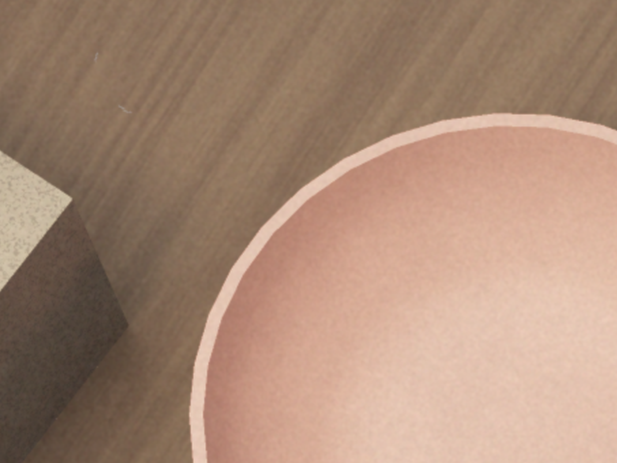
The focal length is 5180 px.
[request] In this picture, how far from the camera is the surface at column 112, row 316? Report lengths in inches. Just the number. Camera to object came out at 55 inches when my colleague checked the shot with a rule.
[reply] 55
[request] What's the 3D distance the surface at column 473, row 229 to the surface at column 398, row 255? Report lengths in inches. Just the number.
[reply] 0.8
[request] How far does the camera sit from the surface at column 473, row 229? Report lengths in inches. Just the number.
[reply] 54.7
